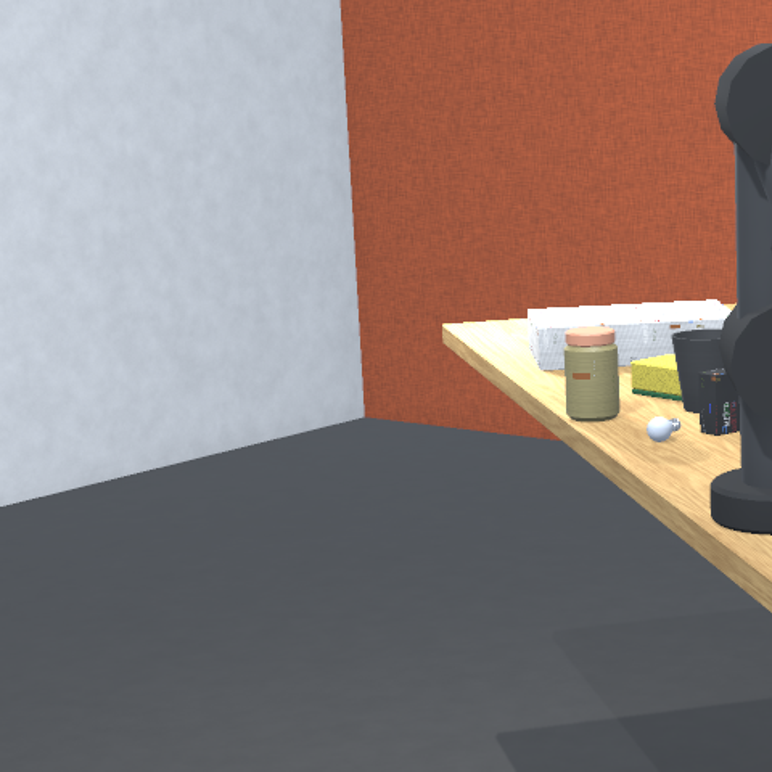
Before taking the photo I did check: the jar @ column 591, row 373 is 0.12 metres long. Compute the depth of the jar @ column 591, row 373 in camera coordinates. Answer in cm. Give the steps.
Actual span ≈ 12.0 cm (as stated)
Opposite edges: (590, 327), (593, 420)
Span in the image = √((593 - 590)² + (420 - 327)²) = 93 px
Focal length ≈ 2040 px
Distance from the camera = focal length × actual span / span in the image = 2040 × 12.0 / 93 = 263.2 cm
